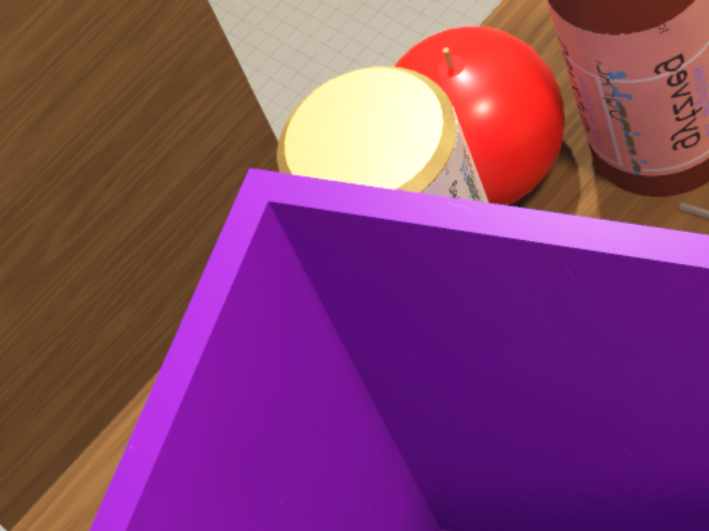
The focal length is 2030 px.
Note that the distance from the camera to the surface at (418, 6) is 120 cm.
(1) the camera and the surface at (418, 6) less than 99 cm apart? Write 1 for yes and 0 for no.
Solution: 0
